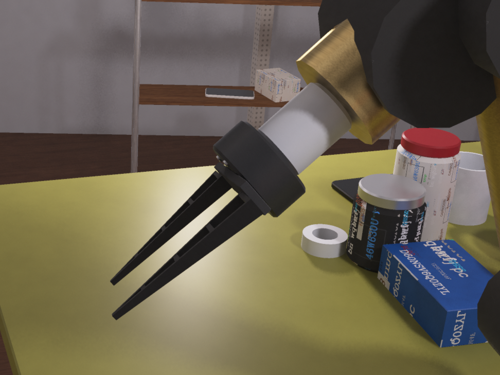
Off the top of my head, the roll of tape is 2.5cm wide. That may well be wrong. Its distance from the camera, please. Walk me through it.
Actual size ≈ 5.3 cm
Opposite edges: (302, 238), (346, 243)
Apparent size = √((346 − 302)² + (243 − 238)²) = 44 px
Focal length ≈ 880 px
Distance = focal length × actual size / apparent size = 880 × 5.3 / 44 = 106.0 cm
